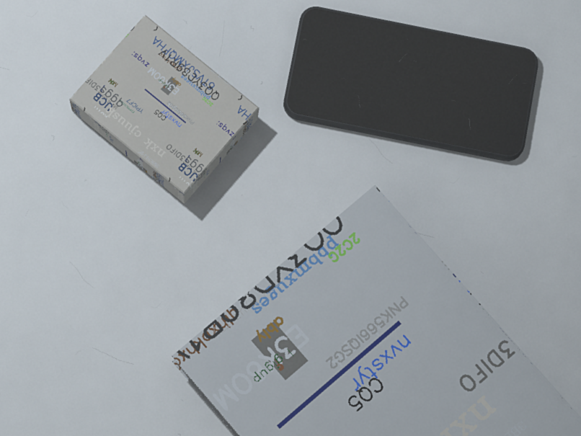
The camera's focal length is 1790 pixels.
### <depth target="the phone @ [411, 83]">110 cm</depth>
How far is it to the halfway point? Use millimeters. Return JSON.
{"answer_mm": 550}

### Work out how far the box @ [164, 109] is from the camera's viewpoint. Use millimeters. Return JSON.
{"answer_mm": 1068}

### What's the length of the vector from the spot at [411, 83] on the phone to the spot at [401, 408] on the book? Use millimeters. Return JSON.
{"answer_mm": 203}

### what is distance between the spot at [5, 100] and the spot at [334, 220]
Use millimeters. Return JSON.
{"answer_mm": 215}

